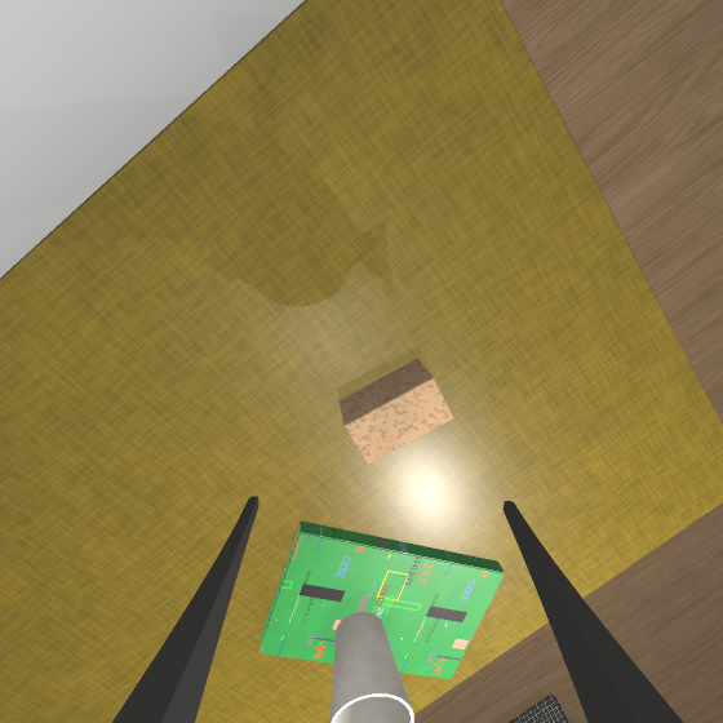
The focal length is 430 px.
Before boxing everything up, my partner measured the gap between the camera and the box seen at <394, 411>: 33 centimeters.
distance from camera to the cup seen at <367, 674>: 36.1 centimeters
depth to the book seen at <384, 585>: 42.3 centimeters
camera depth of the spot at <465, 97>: 31.8 centimeters
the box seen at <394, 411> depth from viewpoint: 33 centimeters
